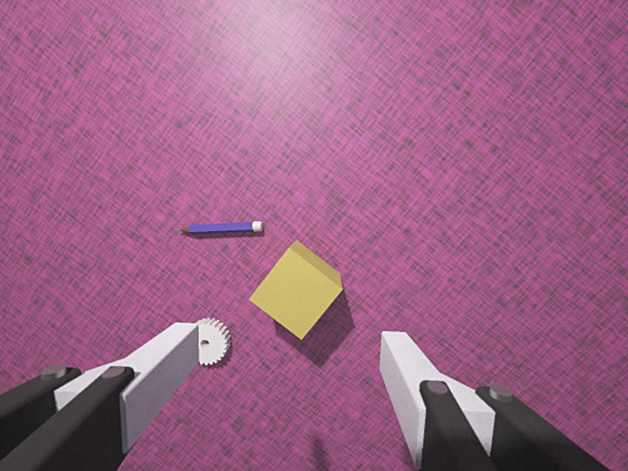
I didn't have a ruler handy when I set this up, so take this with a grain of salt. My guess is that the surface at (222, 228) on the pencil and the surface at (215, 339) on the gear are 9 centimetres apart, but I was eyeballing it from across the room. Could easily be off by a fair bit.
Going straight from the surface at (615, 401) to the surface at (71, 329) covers 57 centimetres.
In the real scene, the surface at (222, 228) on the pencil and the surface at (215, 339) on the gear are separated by 11 centimetres, point to point.
